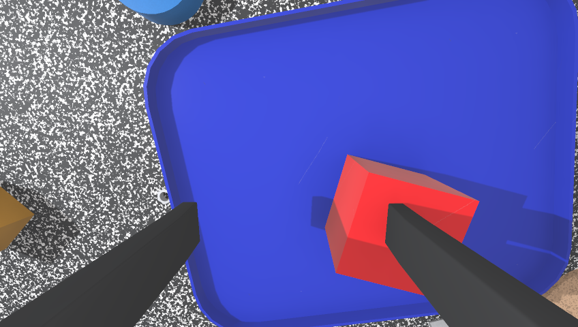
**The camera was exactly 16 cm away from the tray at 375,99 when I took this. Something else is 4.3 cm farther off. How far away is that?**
20.3 cm

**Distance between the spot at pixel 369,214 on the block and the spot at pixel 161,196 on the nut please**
13.4 cm

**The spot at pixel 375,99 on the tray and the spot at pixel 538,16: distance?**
9.9 cm

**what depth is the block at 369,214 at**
12 cm

